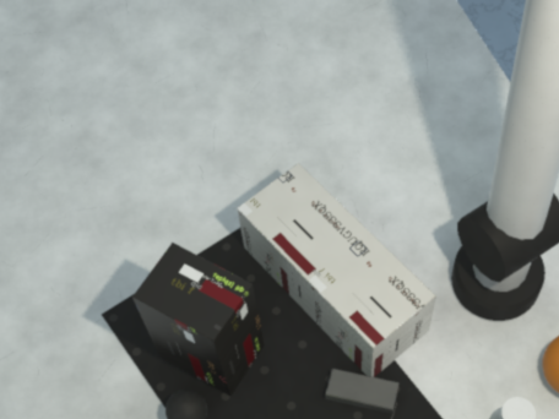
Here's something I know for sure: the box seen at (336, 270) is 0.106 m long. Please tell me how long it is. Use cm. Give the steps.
True size = 10.6 cm, as given
So the length is 10.6 cm.
